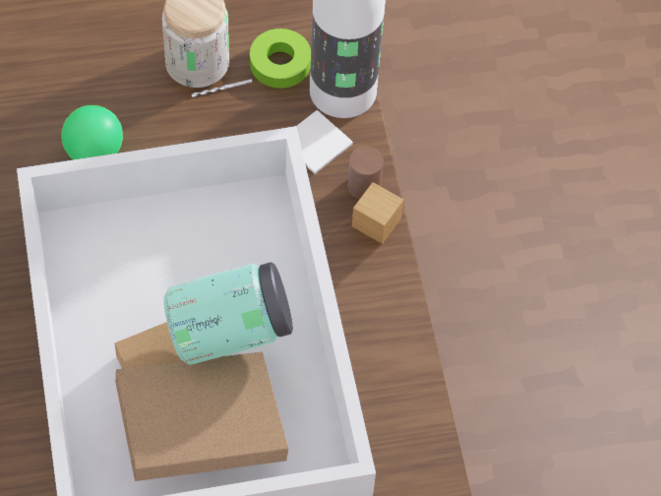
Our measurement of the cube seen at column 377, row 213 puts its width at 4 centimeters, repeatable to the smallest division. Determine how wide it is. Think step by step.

Physical span = 4.0 cm (from the question)
Answer: 4.0 cm
